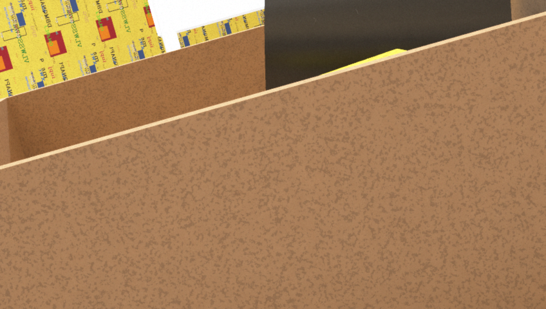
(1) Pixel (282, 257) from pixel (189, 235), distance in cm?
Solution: 2.2 centimeters
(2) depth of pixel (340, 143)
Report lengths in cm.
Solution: 29.2 centimeters
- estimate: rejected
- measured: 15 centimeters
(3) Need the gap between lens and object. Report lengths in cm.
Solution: 15 centimeters
